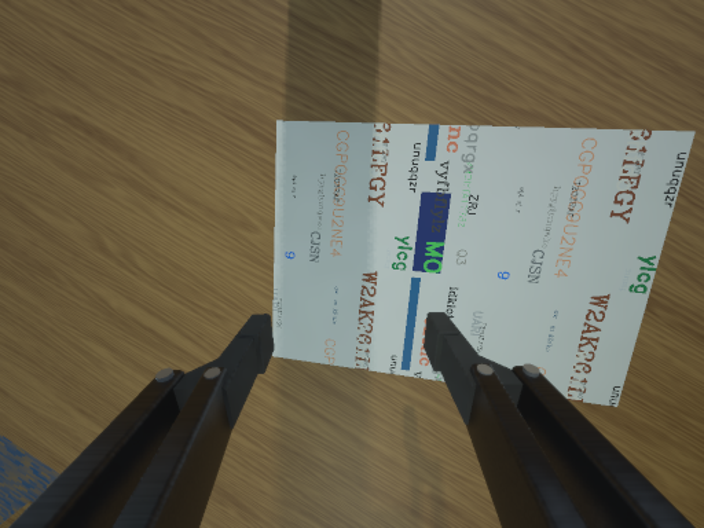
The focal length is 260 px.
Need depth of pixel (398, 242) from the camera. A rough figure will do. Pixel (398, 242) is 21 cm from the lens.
21 cm
